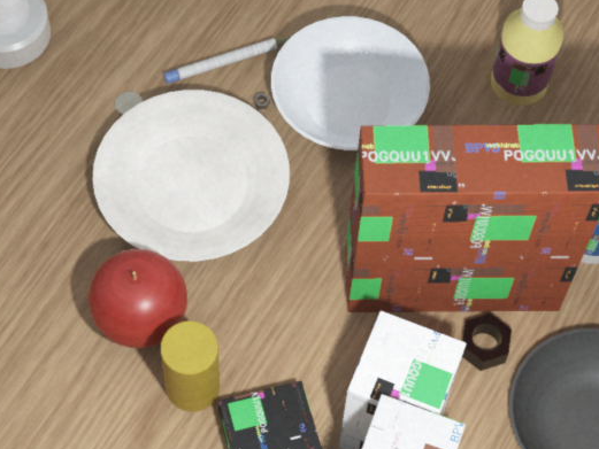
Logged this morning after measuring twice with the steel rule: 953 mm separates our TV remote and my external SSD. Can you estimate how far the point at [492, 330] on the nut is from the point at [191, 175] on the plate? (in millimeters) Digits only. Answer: 295
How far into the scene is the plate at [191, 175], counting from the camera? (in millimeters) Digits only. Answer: 1324
